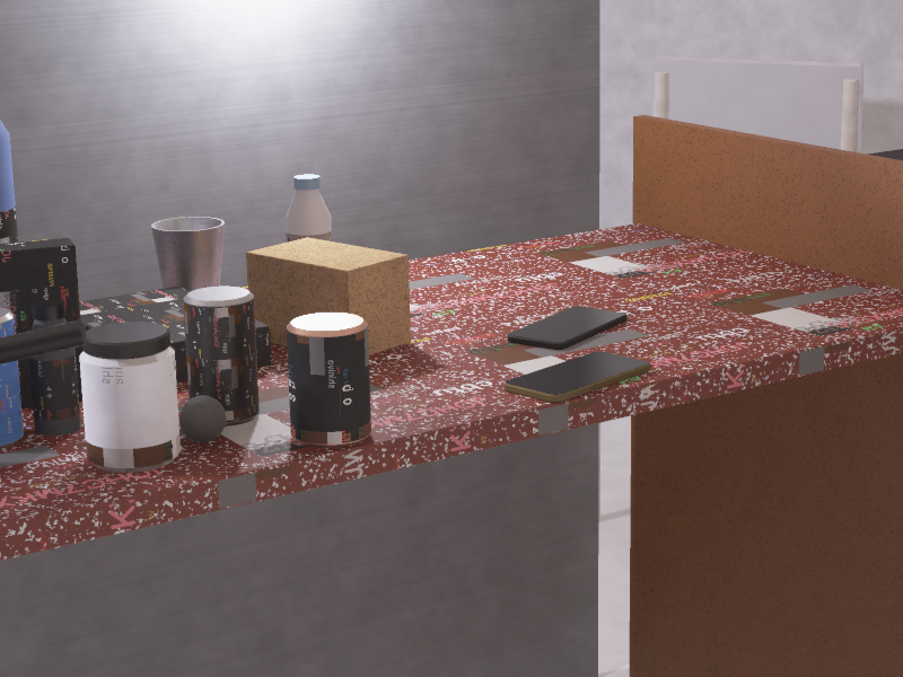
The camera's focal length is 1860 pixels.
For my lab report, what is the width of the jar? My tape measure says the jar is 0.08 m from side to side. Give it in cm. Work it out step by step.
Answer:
Real size = 8.0 cm (your figure)
There's nothing to calculate: the width is 8.0 cm.
